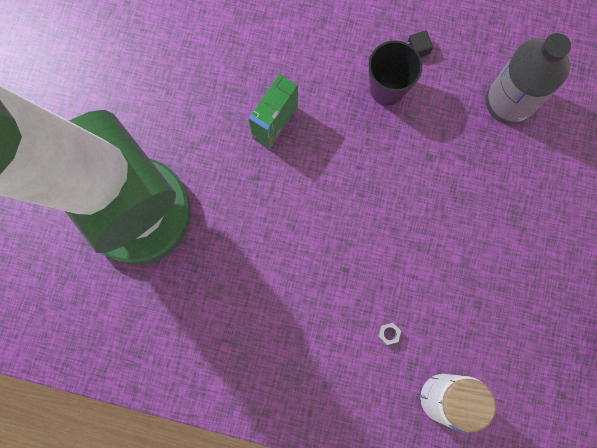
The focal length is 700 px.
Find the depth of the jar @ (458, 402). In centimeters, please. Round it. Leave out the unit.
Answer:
76
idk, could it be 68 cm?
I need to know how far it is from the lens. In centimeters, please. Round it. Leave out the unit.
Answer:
76
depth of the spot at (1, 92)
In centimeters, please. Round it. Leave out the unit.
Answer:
50
